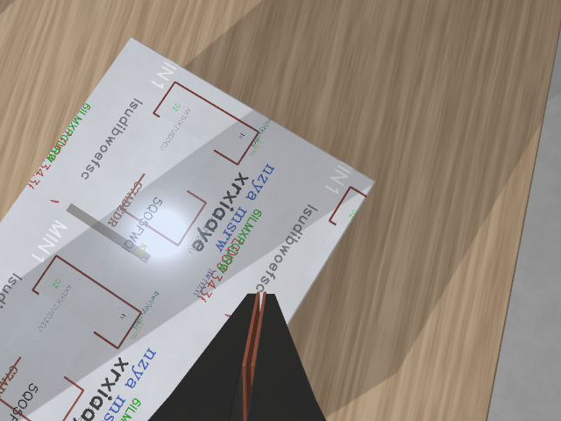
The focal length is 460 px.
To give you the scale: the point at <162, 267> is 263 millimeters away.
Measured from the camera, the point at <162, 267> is 263 millimeters away.
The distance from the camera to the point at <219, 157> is 270 millimeters.
